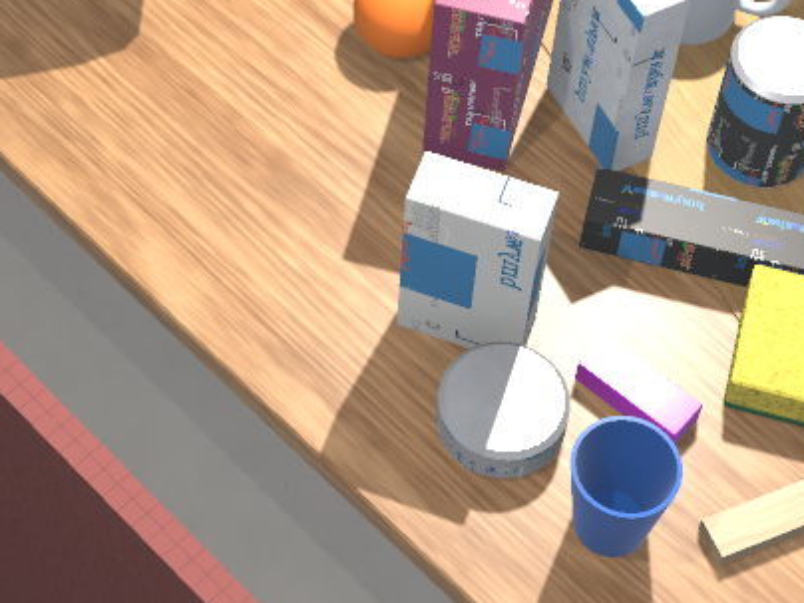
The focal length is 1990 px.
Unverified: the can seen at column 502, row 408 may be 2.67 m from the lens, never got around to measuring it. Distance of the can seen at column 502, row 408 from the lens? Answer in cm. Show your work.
Real size ≈ 8.2 cm
Edges: (439, 402), (567, 418)
Size in pixels = sqrt((567 - 439)^2 + (418 - 402)^2) = 129 px
Depth = focal length * real size / size in pixels = 1990 * 8.2 / 129 = 126.5 cm
